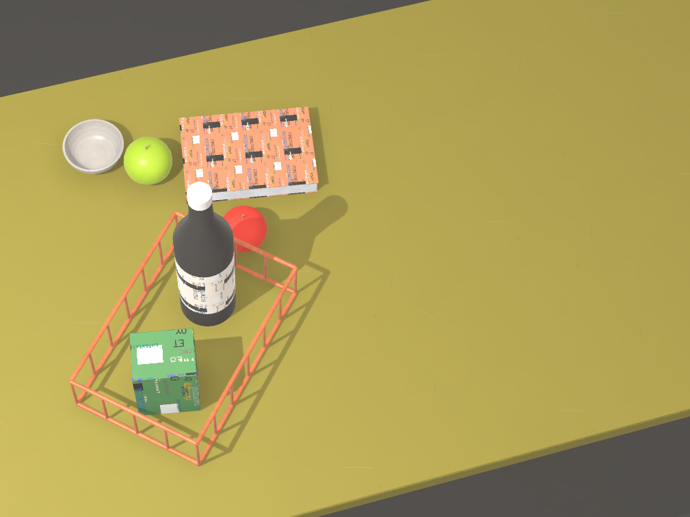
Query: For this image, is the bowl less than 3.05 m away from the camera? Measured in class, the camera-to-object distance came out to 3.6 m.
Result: no
